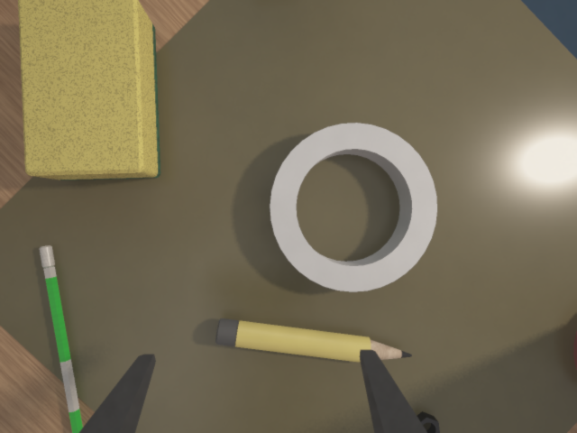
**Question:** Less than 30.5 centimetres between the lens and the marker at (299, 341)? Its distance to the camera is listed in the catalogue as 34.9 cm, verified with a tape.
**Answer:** no

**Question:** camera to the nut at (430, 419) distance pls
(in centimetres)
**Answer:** The camera sees the nut at (430, 419) at a depth of 36.8 centimetres.

